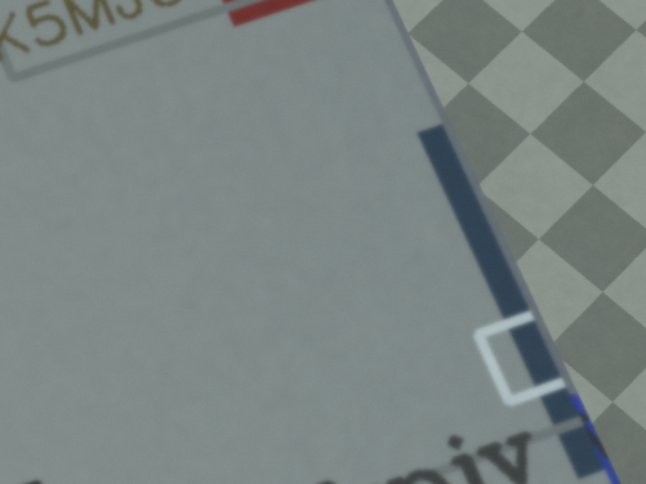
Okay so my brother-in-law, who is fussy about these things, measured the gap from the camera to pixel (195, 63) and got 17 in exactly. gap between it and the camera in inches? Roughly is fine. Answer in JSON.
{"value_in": 17}
